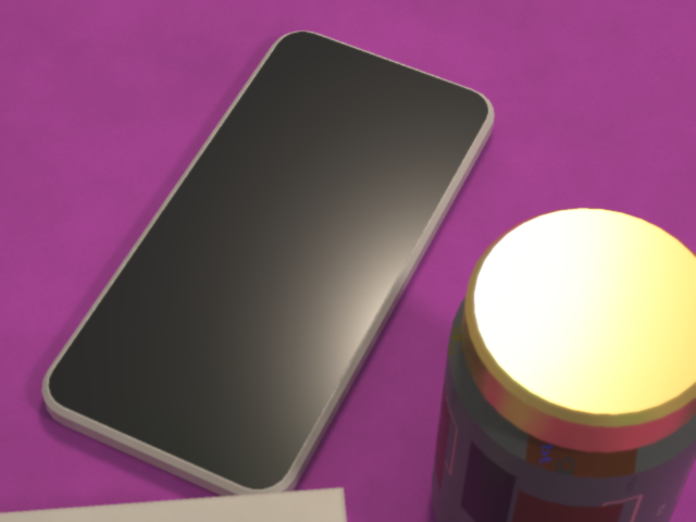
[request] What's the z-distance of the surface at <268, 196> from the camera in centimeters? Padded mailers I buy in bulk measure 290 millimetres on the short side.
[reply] roughly 46.7 centimeters
